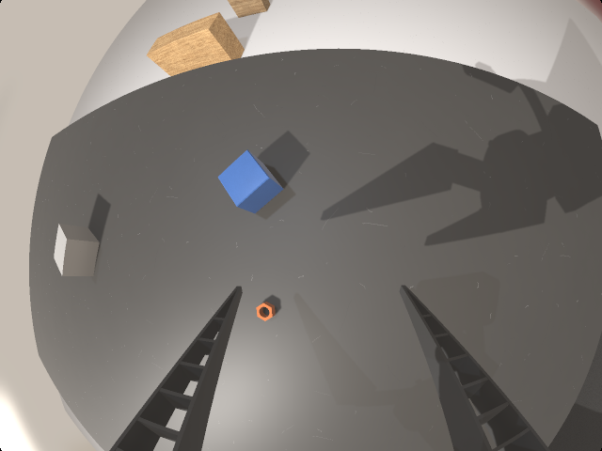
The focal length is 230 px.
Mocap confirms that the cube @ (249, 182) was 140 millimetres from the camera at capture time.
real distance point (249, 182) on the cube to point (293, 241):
49 millimetres
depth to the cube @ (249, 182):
140 millimetres
